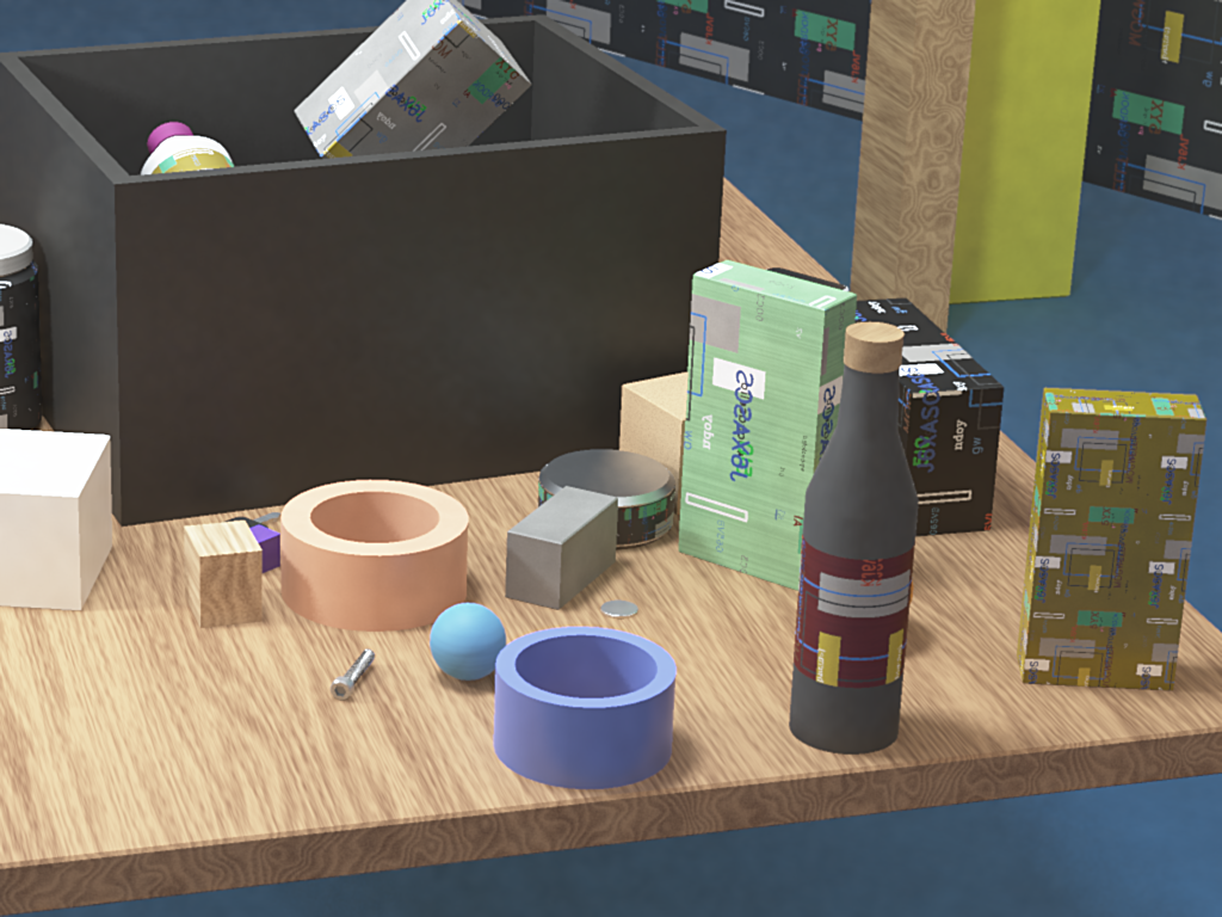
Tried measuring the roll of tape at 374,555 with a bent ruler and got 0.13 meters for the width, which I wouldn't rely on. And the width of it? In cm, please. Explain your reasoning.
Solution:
Depth ~ 179.4 cm
Edge pixels: (282, 555), (467, 555)
Size in the image = 467 - 282 = 185 px
Focal length ~ 3090 px
Real size = depth * size in the image / focal length = 179.4 * 185 / 3090 = 10.7 cm
